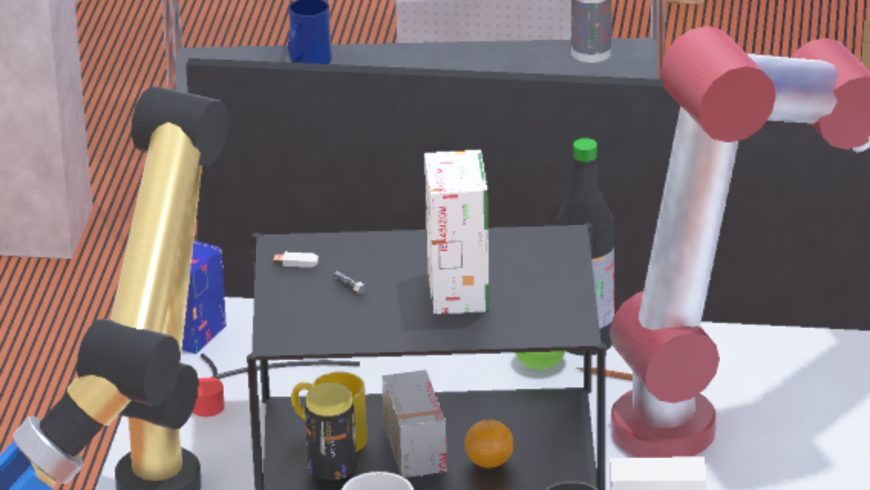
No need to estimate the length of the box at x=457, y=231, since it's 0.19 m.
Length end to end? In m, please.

0.19 m

